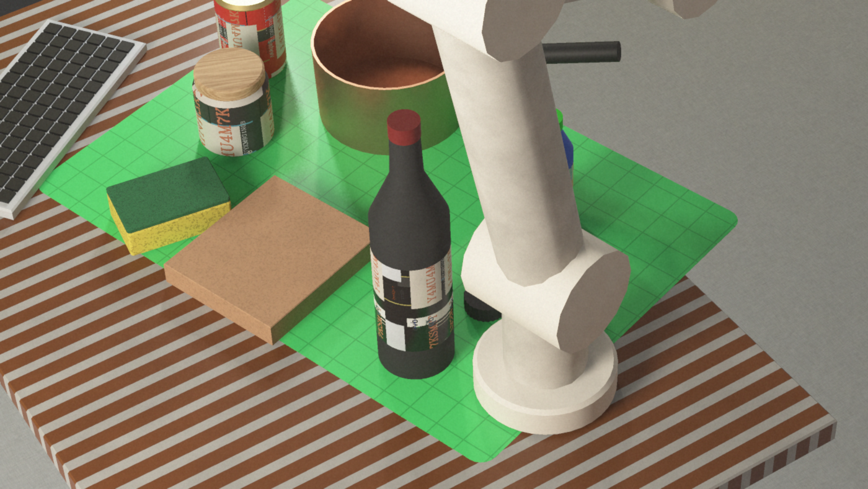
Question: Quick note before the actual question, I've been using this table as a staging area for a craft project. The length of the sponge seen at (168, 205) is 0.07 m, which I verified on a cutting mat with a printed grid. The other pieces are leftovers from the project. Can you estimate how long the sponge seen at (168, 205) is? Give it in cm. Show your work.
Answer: Physical size = 7.0 cm, as given
No estimate is needed, so the answer is 7.0 cm.
